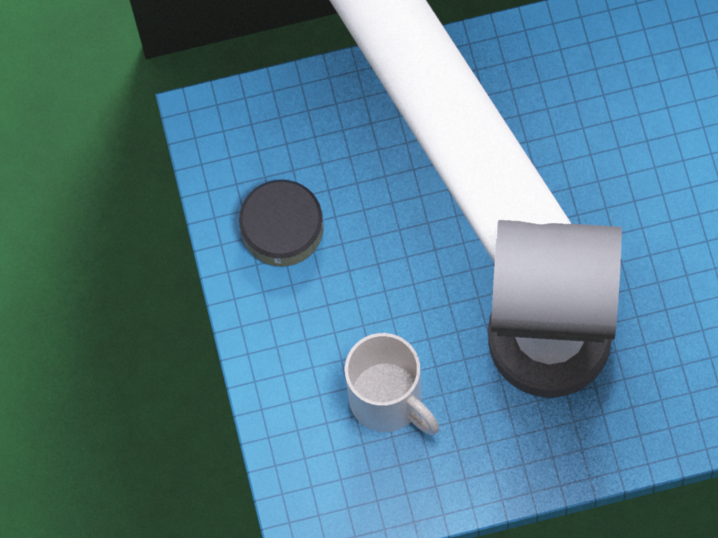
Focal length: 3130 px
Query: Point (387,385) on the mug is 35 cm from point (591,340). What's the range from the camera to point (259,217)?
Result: approx. 434 cm
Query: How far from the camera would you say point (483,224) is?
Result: approx. 358 cm
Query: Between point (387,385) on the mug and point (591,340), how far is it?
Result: 35 cm
